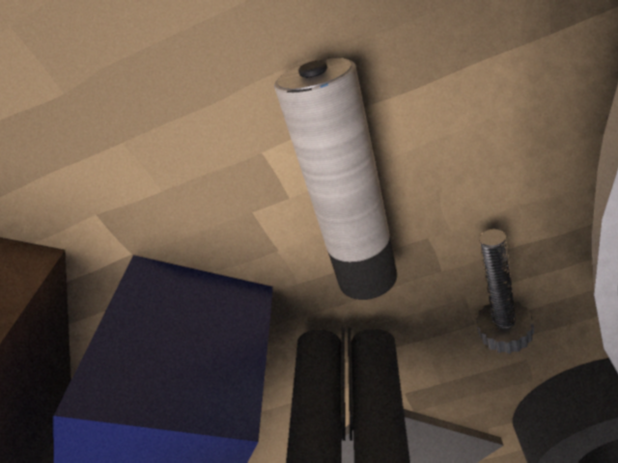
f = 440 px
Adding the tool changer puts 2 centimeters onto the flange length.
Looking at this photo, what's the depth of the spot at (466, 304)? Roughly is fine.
12 centimeters
